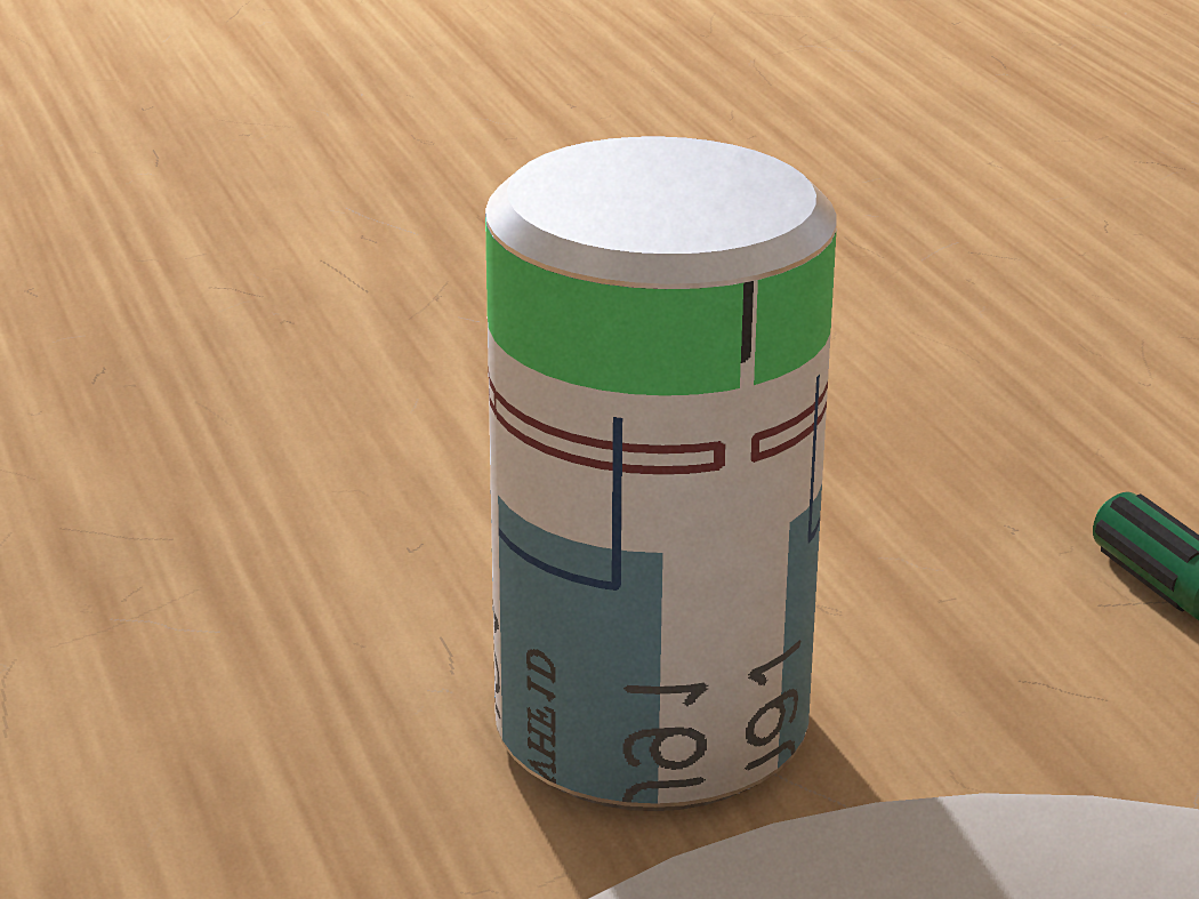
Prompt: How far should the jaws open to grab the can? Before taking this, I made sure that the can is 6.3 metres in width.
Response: About 0.064 metres, going by the photo. Is 6.3 metres a typo?

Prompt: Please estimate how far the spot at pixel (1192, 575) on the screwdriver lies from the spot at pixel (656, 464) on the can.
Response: 0.161 metres

